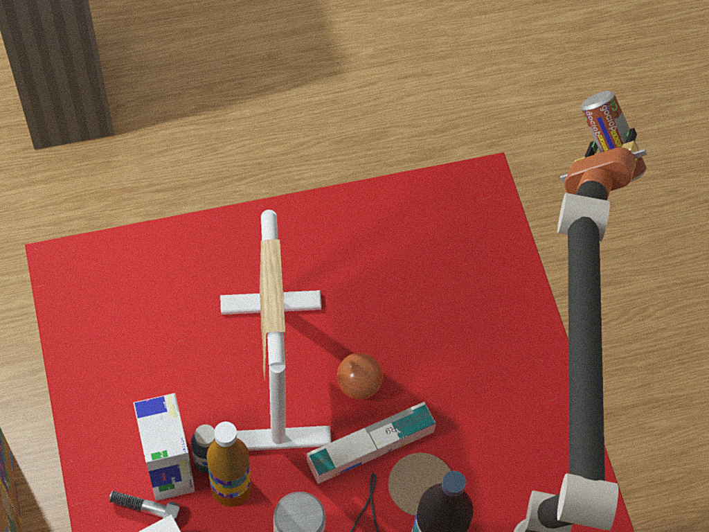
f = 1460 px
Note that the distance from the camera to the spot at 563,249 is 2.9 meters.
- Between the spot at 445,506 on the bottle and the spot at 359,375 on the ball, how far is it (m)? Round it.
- 0.3 meters
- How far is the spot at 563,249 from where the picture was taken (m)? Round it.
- 2.9 meters
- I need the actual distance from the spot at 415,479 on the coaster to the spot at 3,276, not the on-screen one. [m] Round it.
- 1.2 meters
